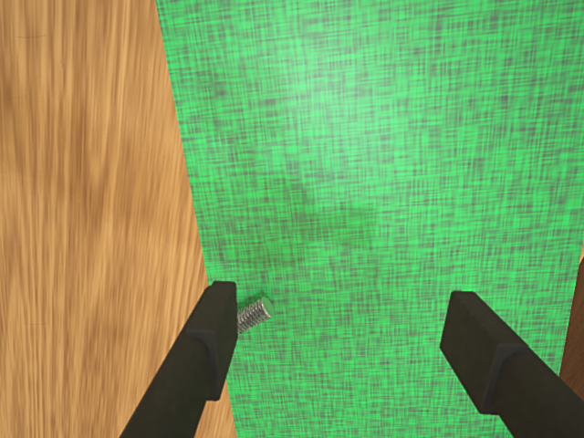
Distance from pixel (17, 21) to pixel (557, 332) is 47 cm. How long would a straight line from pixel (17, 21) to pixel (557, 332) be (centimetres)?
47 cm
